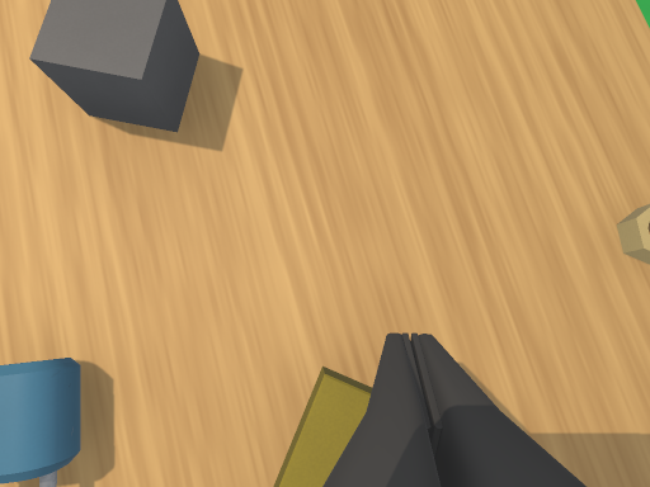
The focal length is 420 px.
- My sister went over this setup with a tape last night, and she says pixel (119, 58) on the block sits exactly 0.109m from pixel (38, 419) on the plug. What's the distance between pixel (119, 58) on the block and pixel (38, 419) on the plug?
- 0.109m
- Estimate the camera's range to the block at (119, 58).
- 0.128m
